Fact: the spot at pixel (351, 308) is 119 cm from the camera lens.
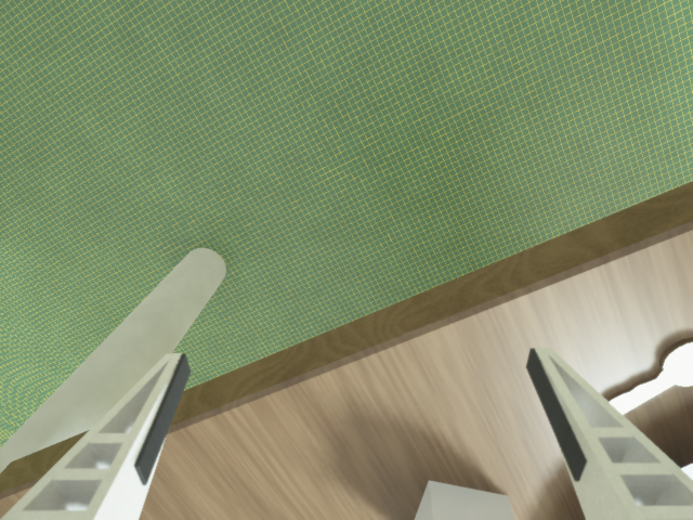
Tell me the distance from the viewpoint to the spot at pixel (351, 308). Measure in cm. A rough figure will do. 119 cm
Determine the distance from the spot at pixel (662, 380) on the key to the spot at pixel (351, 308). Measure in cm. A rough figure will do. 100 cm
